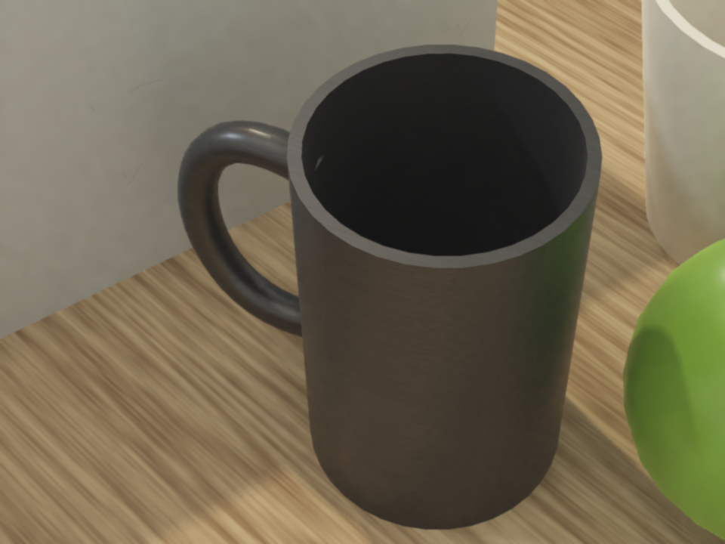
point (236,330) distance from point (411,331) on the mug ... 11.1 centimetres
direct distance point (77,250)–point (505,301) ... 14.7 centimetres
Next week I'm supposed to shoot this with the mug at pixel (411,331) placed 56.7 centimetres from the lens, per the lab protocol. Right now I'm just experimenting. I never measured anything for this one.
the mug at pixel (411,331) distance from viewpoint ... 28.8 centimetres
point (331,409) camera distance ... 32.9 centimetres
